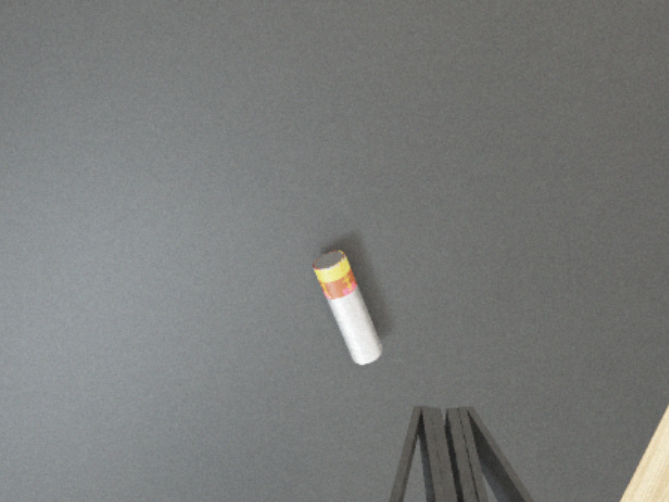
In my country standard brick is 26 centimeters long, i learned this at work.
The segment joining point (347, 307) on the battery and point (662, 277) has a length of 17.4 centimeters.
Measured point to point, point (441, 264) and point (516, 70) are 11 centimeters apart.
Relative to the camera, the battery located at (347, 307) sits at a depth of 35.1 centimeters.
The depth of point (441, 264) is 35.7 centimeters.
